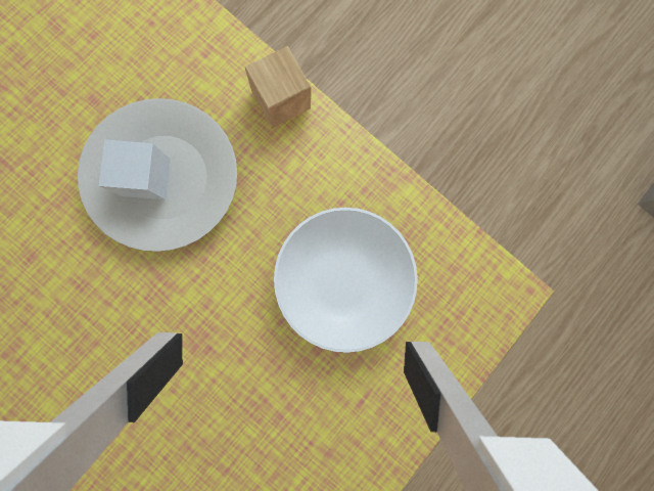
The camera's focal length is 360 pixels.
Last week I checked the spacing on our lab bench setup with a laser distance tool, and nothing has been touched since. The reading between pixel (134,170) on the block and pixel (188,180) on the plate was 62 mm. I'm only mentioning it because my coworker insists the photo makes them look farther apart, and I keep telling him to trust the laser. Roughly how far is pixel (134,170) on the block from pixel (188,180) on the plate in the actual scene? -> 62 mm.
